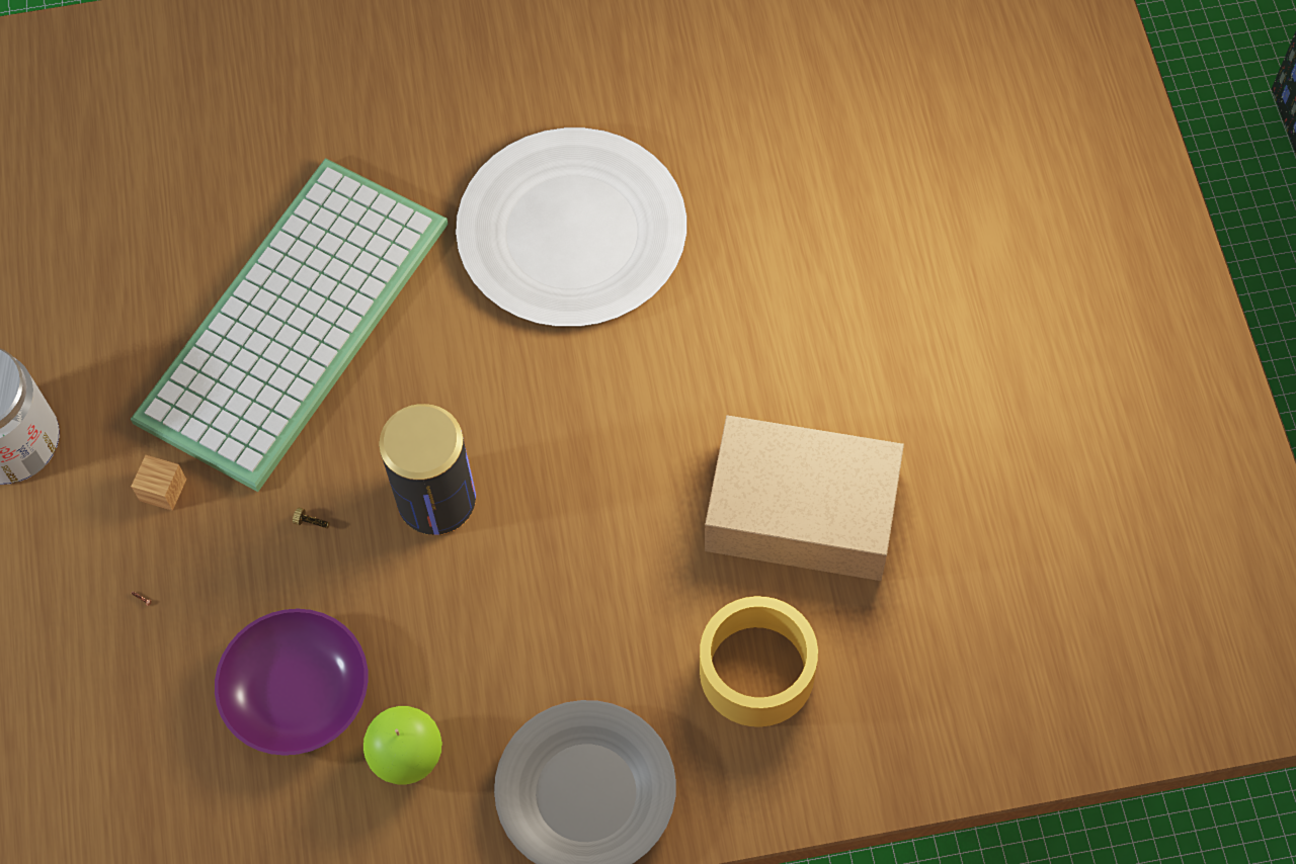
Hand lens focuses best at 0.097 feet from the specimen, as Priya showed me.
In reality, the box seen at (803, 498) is 0.5 feet wide.
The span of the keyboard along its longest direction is 1 foot.
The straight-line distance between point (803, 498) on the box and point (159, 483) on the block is 1.8 feet.
